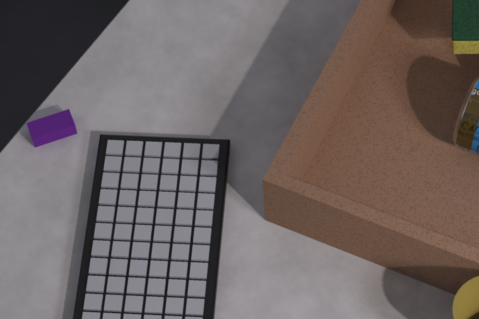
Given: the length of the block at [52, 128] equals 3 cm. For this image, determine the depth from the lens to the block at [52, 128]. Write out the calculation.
Physical size: about 3.0 cm (given)
Opposite edges: (30, 135), (73, 121)
Apparent size = sqrt((73 - 30)^2 + (135 - 121)^2) = 45 px
Focal length: about 1440 px
Depth = focal length * physical size / apparent size = 1440 * 3.0 / 45 = 96.0 cm
